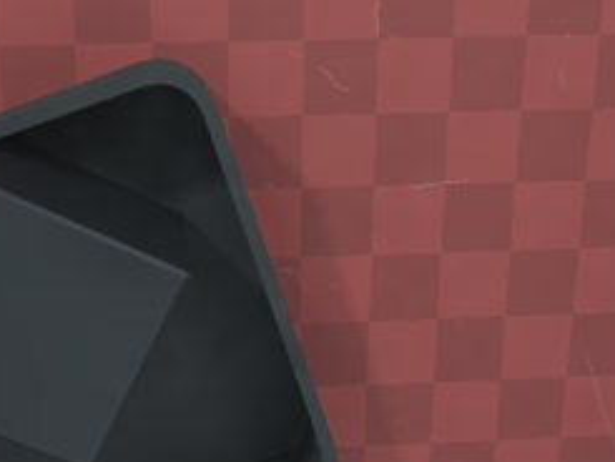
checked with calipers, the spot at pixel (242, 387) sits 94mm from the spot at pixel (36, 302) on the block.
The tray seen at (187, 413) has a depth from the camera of 276mm.
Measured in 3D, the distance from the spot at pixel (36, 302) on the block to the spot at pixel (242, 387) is 94mm.
